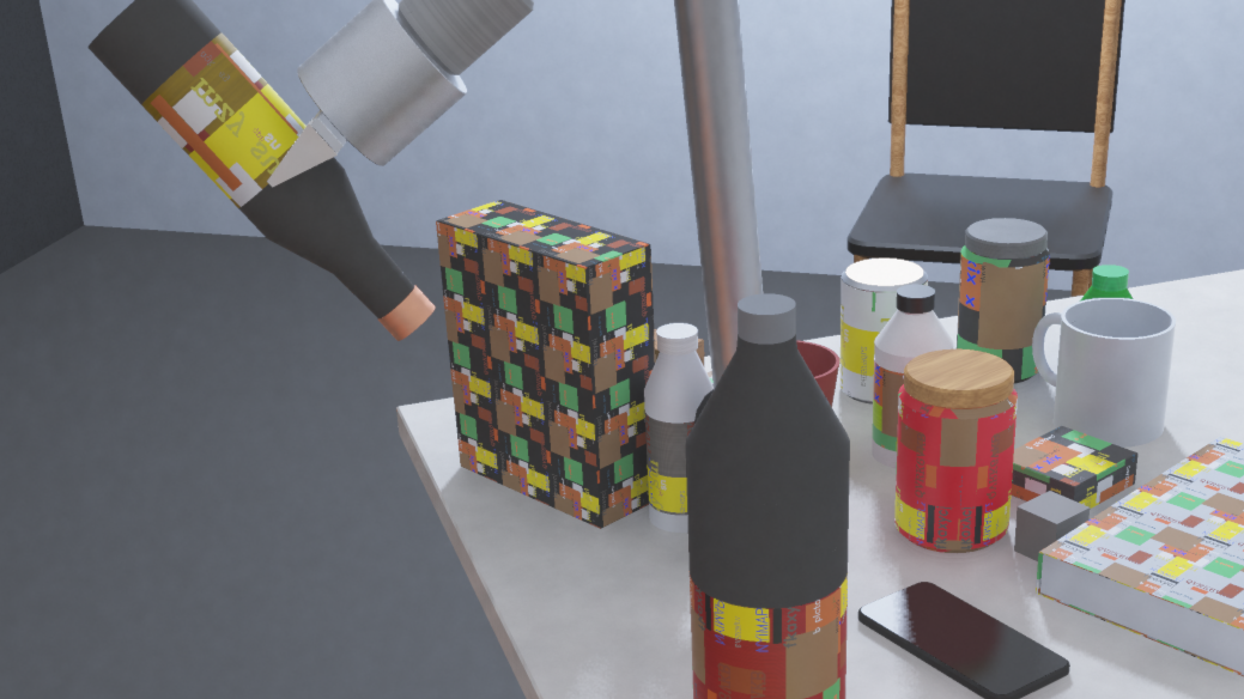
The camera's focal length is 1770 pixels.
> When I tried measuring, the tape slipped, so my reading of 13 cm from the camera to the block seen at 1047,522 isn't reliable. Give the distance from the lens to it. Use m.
About 1.27 m.
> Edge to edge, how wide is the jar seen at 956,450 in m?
About 0.08 m.
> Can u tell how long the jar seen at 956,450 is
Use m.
About 0.15 m.
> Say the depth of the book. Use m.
About 1.22 m.
